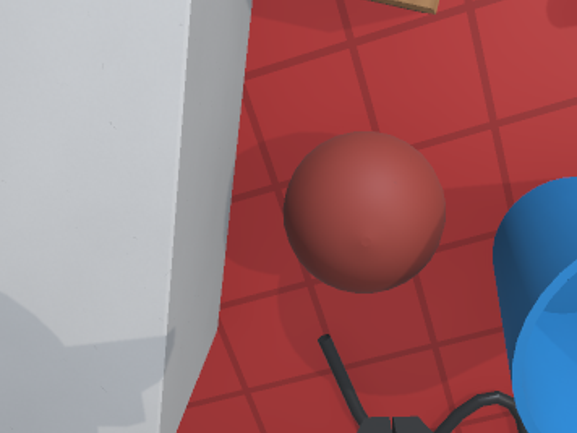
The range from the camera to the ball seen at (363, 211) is 190 millimeters.
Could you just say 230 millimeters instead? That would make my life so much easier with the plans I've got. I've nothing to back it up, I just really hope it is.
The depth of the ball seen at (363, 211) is 190 millimeters.
